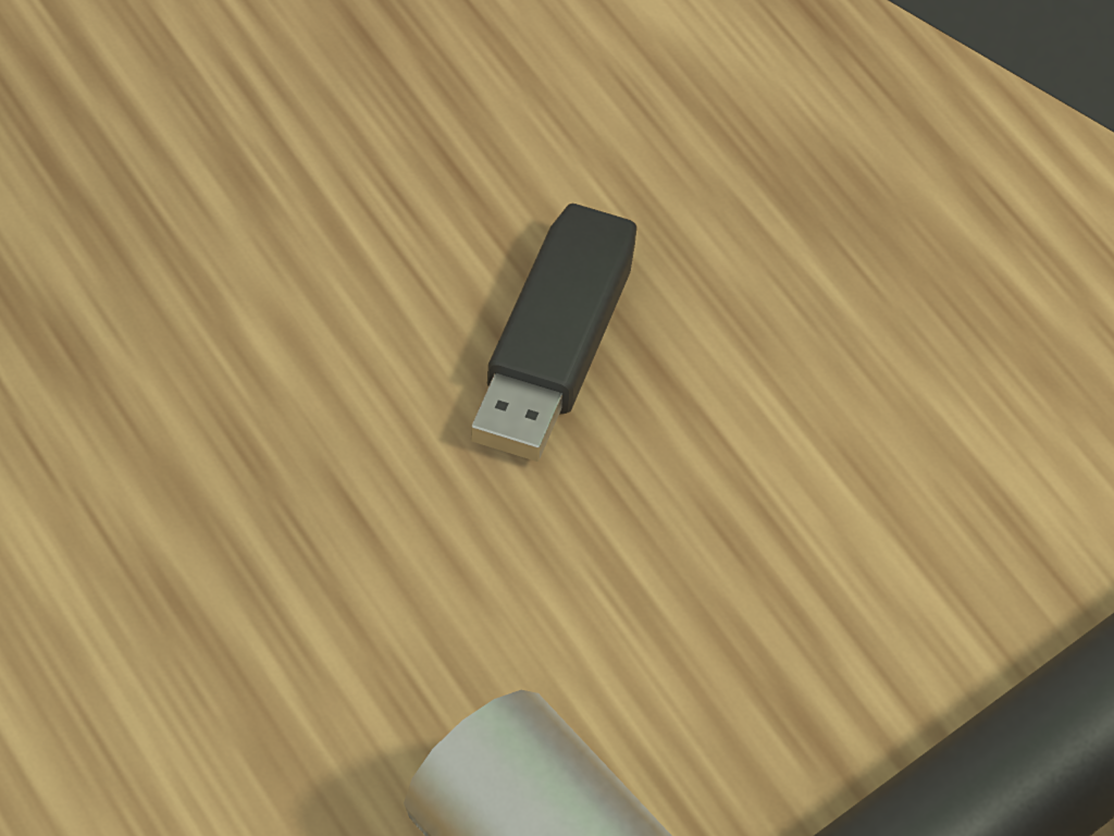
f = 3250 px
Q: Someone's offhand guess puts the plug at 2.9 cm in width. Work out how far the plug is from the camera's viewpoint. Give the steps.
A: Real span: about 1.6 cm
Edges: (512, 313), (597, 350)
Span in the image = sqrt((597 - 512)^2 + (350 - 313)^2) = 93 px
Distance from the camera = focal length * real span / span in the image = 3250 * 1.6 / 93 = 55.9 cm
